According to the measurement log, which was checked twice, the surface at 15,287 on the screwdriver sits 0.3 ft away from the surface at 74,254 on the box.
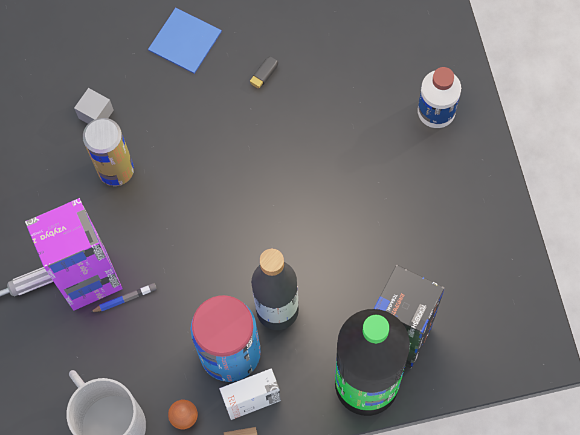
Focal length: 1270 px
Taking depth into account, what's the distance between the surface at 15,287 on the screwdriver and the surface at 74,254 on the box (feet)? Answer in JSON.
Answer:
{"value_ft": 0.3}
